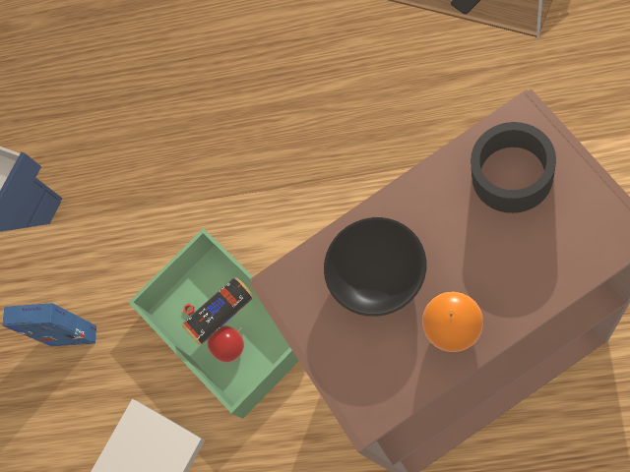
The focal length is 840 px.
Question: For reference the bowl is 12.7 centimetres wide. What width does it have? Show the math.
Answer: Real size = 12.7 cm (given)
So the width is 12.7 cm.
